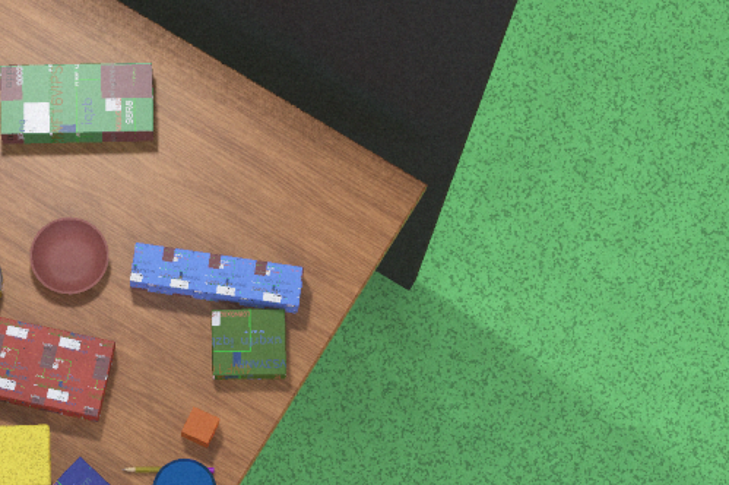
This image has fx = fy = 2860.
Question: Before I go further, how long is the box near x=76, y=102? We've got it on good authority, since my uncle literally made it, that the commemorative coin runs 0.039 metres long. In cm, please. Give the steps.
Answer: Depth ≈ 344.3 cm
Opposite edges: (0, 104), (152, 101)
Apparent span = √((152 - 0)² + (104 - 101)²) = 152 px
Physical span = depth × apparent span / focal length = 344.3 × 152 / 2860 = 18.3 cm
